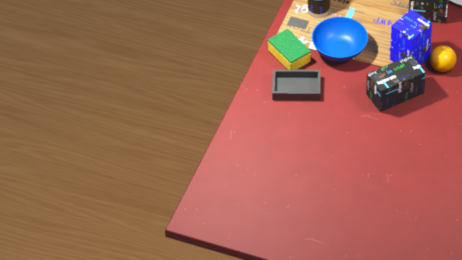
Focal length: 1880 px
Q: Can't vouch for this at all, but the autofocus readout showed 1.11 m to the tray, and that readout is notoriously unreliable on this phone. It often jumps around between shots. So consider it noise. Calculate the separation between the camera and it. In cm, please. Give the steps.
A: Physical span: about 11.2 cm
Edges: (272, 84), (320, 85)
Apparent span = sqrt((320 - 272)^2 + (85 - 84)^2) = 48 px
Distance from the camera = focal length * physical span / apparent span = 1880 * 11.2 / 48 = 438.7 cm
